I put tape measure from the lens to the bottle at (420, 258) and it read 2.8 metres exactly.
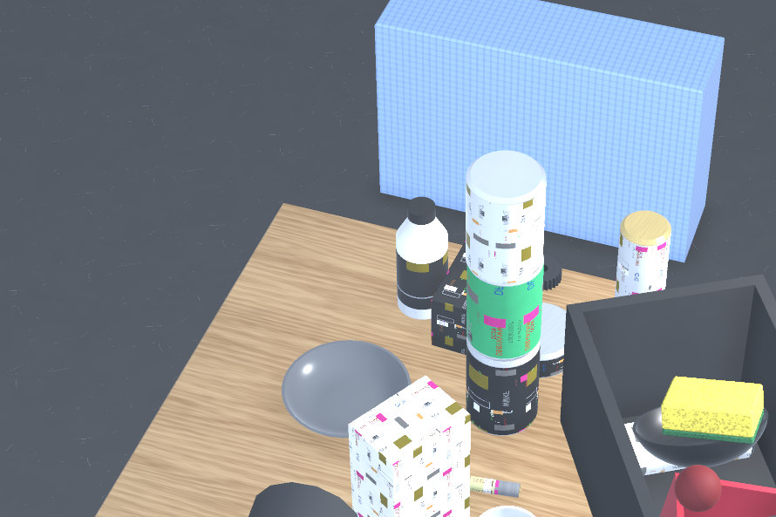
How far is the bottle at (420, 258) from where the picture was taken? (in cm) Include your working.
Distance = 280.0 cm (given)
Answer: 280.0 cm
